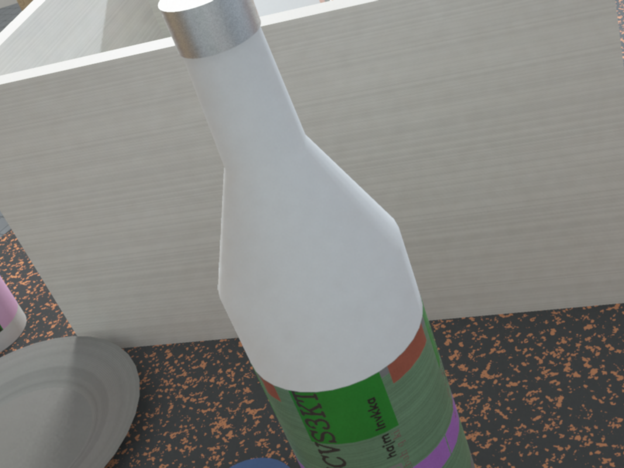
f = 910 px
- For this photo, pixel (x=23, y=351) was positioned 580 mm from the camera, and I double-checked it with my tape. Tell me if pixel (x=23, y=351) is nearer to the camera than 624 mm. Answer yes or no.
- yes
